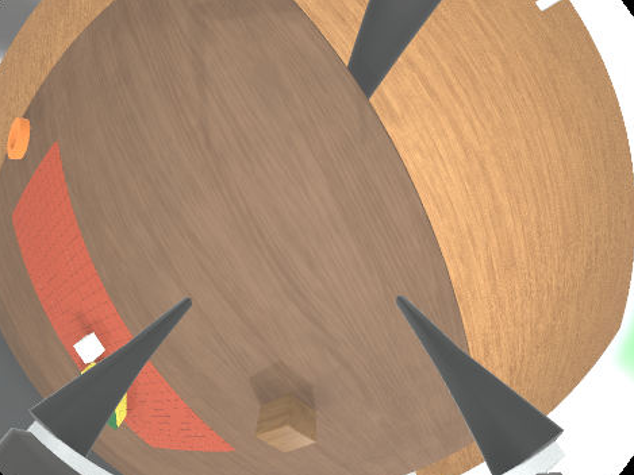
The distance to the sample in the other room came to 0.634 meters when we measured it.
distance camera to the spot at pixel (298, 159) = 0.166 meters
